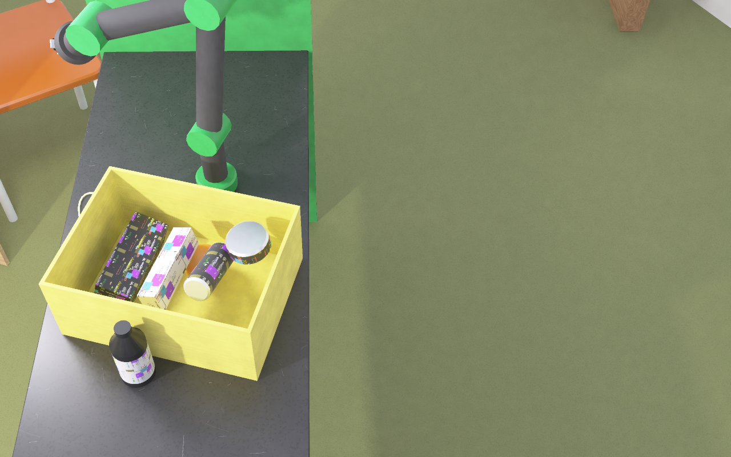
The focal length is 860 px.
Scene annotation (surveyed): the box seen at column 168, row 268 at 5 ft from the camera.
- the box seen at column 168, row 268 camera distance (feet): 5
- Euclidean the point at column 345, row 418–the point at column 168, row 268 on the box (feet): 3
